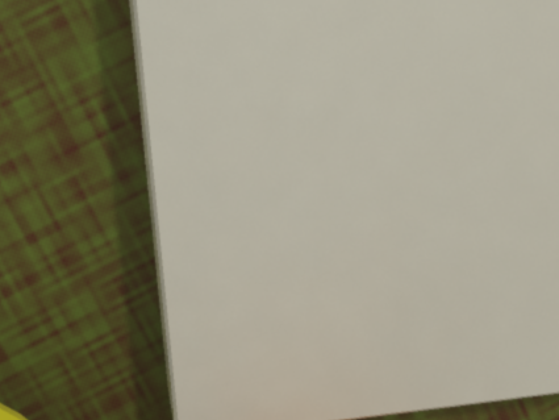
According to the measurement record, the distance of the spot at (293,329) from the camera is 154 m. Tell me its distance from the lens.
Roughly 154 millimeters. The 154 m figure must have the wrong number or unit.
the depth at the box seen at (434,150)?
Roughly 156 millimeters.
